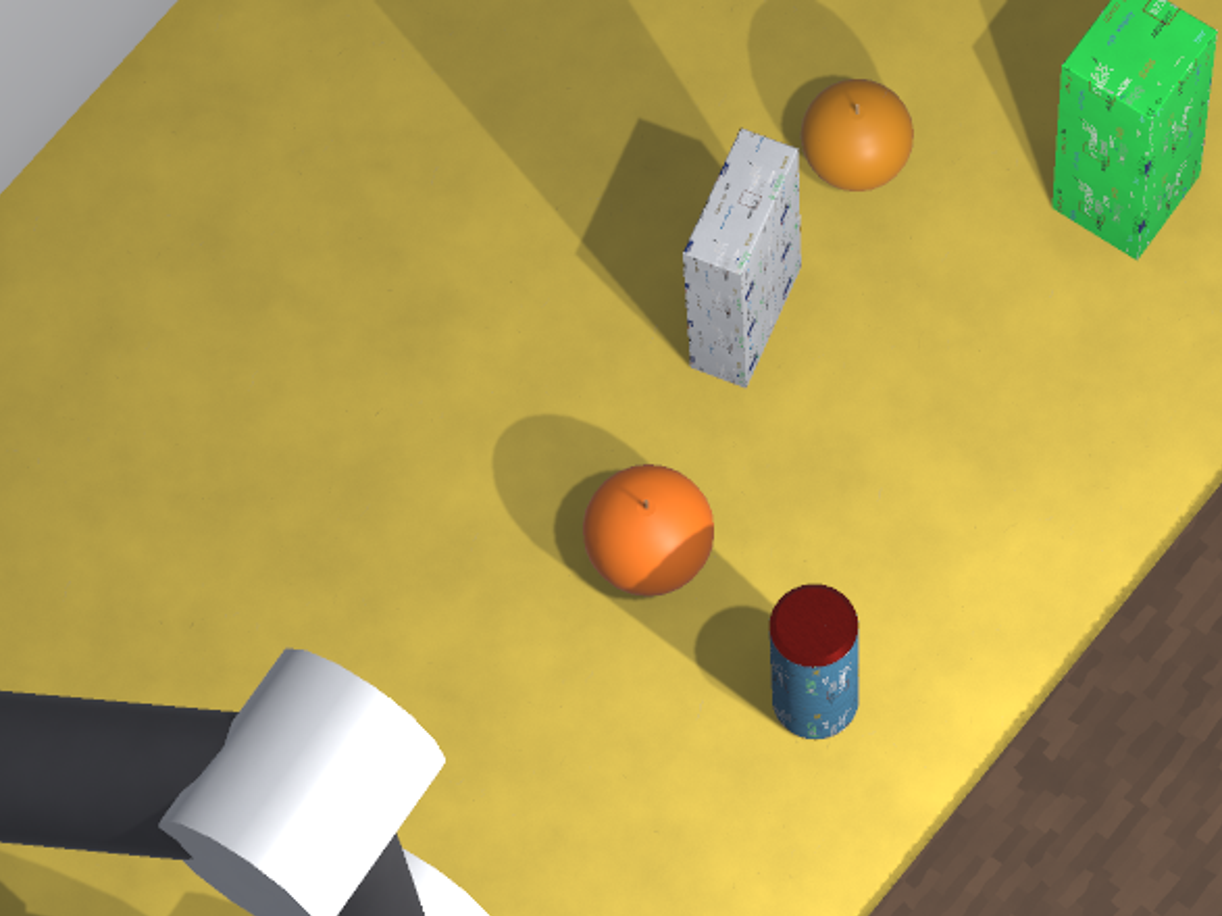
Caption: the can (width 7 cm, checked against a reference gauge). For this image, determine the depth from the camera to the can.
472 cm

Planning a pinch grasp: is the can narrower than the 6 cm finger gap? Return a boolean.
false

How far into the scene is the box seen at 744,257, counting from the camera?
479 cm

